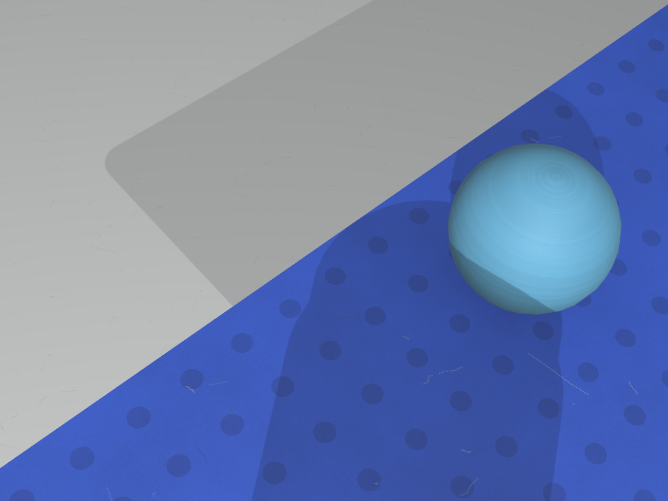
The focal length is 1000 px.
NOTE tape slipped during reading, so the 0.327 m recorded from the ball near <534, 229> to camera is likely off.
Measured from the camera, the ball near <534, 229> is 0.303 m away.
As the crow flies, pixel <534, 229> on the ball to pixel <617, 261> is 0.073 m.
